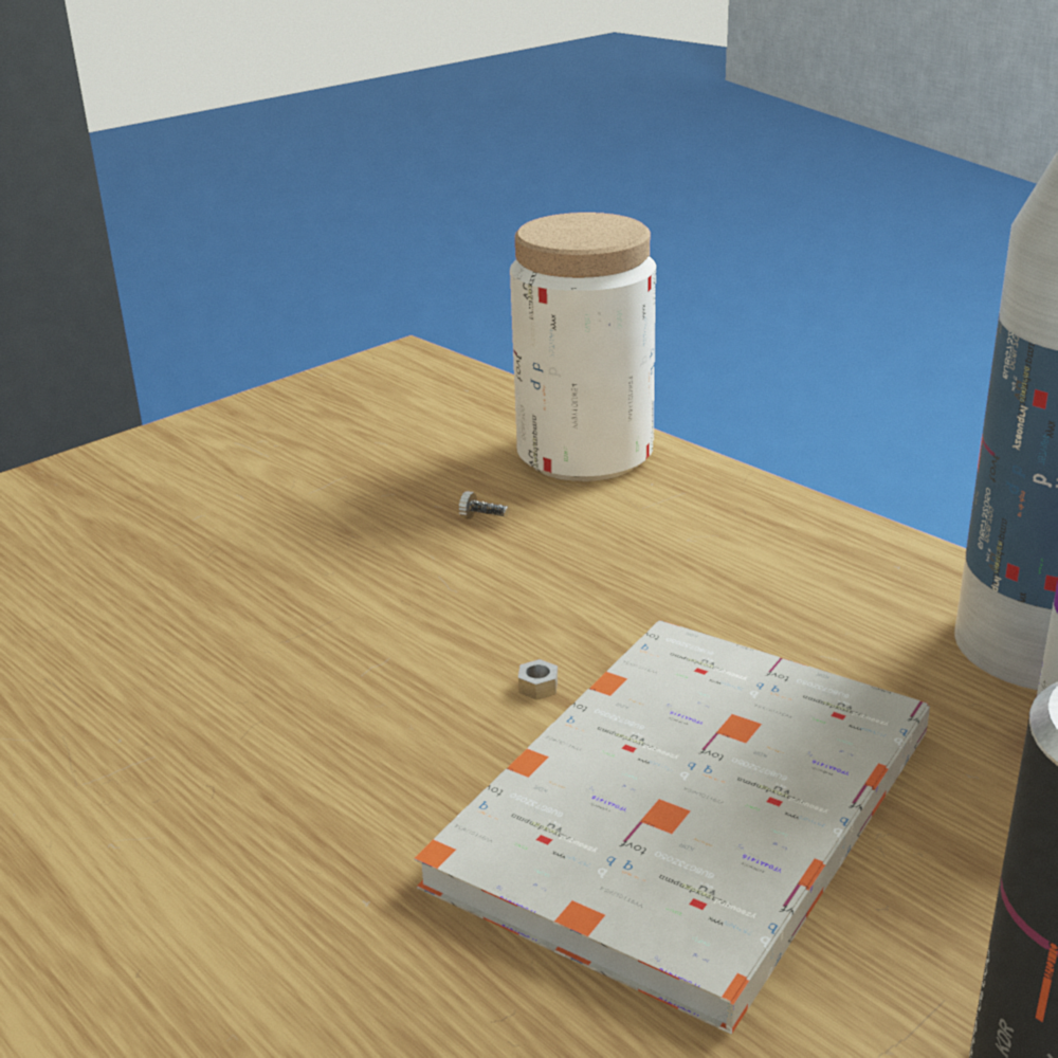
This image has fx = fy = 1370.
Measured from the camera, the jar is 718 mm away.
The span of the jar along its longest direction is 146 mm.
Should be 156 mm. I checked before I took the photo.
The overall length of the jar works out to 156 mm.
